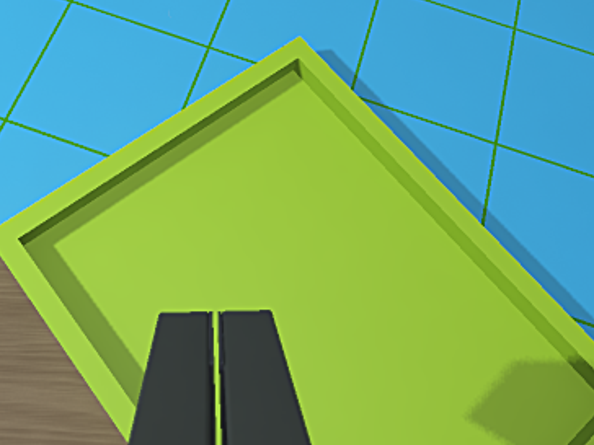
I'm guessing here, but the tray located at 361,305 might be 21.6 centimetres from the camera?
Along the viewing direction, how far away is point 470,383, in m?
About 0.205 m.
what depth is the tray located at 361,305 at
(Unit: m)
About 0.206 m.
